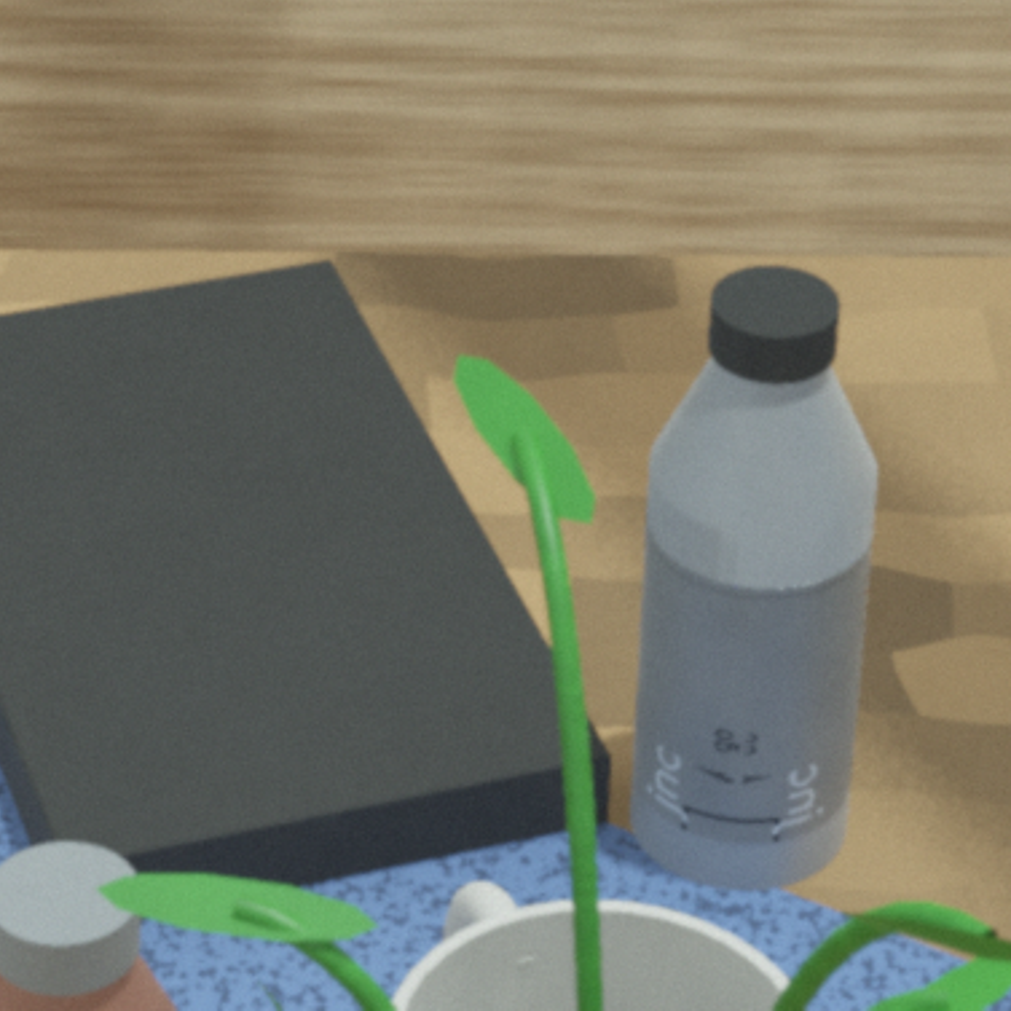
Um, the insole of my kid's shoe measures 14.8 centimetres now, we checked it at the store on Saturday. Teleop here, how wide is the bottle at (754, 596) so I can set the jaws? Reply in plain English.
Somewhere near 5.2 centimetres.

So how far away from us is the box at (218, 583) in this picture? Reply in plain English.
The camera is 118.9 centimetres from the box at (218, 583).

